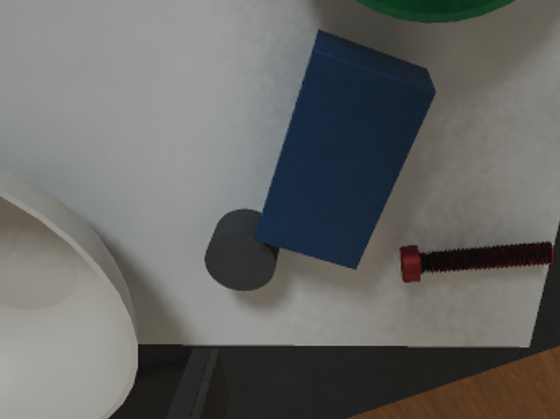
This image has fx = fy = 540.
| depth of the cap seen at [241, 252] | 25.7 cm |
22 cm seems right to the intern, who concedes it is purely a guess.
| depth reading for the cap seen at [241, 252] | 25.7 cm |
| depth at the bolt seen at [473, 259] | 25.6 cm |
